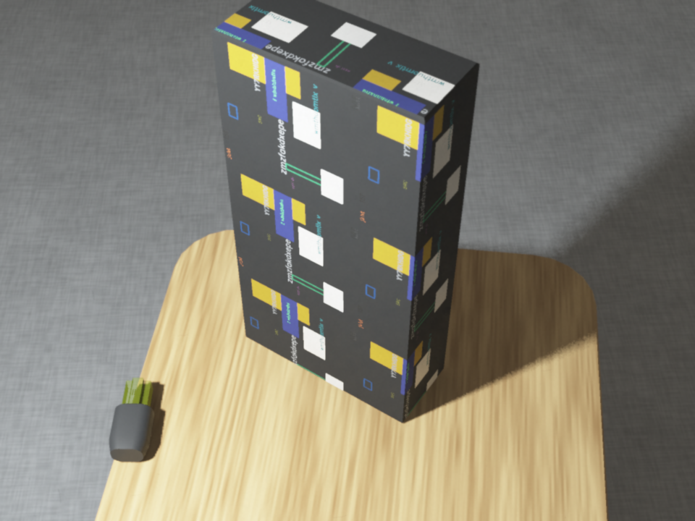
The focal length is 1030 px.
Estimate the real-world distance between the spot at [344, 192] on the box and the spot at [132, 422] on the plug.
15.3 centimeters.
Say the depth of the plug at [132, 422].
46.1 centimeters.
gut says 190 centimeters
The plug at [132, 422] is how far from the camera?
46.1 centimeters.
